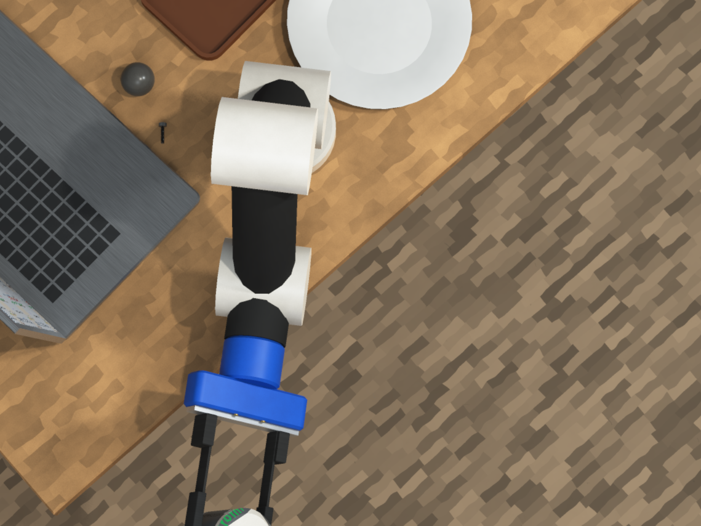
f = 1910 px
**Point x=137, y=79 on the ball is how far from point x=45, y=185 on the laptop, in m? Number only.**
0.16

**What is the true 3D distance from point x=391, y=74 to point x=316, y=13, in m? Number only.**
0.11

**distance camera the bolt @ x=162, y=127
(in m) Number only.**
2.22

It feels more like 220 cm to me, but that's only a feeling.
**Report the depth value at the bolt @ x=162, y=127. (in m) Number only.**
2.22

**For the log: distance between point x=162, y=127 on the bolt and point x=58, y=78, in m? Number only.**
0.14

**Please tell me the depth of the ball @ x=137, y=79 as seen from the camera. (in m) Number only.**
2.2

